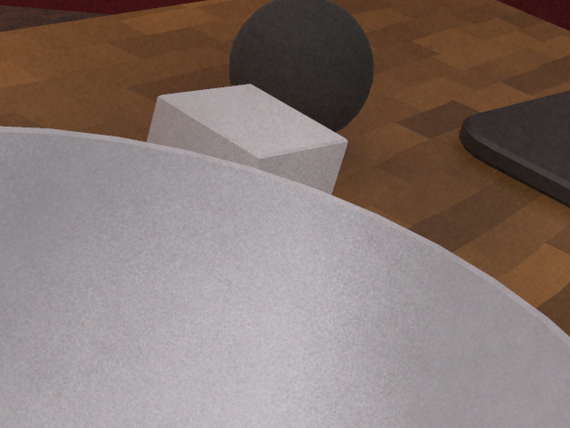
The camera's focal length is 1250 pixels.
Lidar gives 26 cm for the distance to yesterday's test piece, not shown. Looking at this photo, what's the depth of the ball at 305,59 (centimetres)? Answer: 46 cm
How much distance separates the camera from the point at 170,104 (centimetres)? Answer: 33.8 cm
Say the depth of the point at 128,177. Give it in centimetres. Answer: 29.6 cm
